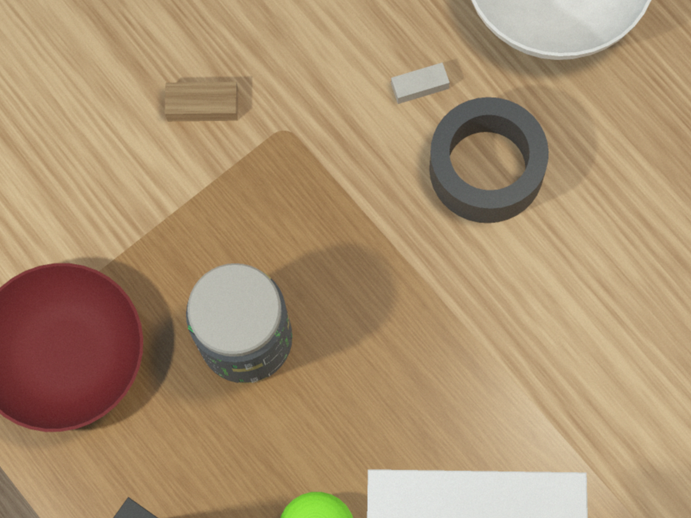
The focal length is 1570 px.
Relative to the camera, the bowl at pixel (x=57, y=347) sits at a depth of 1.49 meters.
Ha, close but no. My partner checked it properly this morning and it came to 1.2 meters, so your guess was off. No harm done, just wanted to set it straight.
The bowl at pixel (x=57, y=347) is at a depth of 1.2 meters.
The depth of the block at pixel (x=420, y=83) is 1.24 meters.
